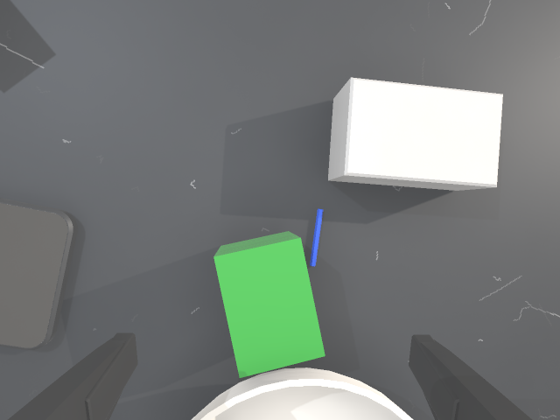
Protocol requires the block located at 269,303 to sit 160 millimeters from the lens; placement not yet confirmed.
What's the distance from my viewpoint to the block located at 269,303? Depth: 157 millimeters.
